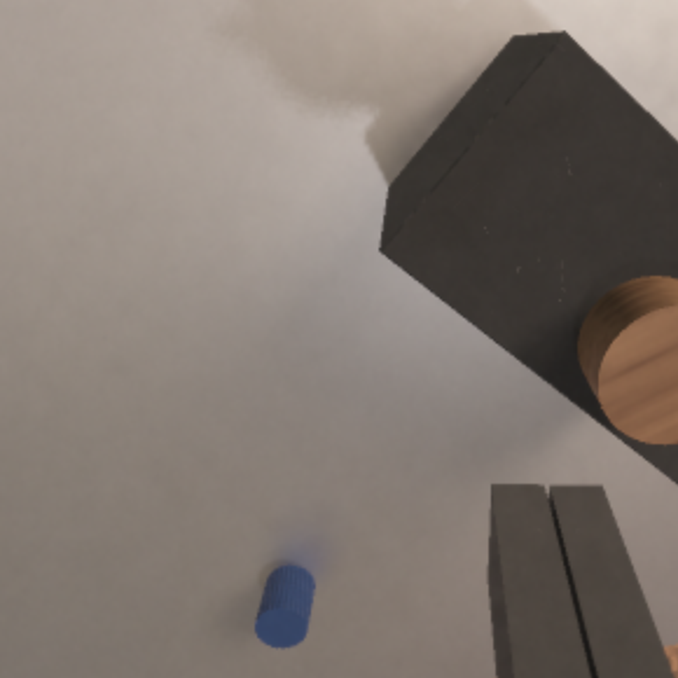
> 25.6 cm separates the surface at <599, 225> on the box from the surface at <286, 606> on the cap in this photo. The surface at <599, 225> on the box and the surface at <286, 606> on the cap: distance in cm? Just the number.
25.6
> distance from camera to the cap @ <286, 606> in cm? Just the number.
35.5
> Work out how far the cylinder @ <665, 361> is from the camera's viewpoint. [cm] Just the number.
18
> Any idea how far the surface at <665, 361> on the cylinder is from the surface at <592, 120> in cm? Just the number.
7.1
